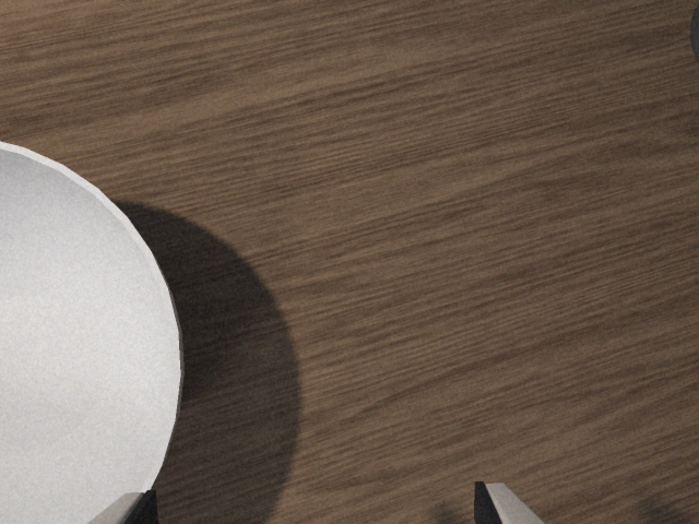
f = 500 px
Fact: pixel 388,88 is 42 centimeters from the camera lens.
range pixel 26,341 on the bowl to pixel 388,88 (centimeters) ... 33.8
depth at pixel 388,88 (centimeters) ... 42
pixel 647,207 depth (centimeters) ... 41.7
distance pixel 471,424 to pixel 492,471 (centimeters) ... 3.8
